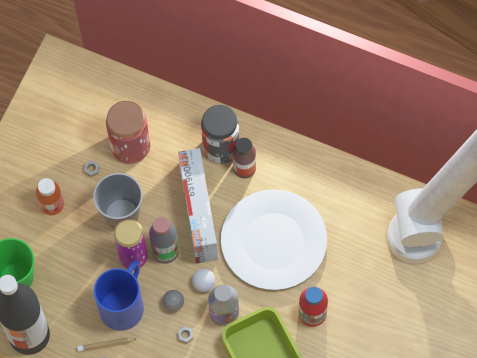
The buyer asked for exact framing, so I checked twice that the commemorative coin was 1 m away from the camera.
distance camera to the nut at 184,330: 3.31 m
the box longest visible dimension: 0.21 m
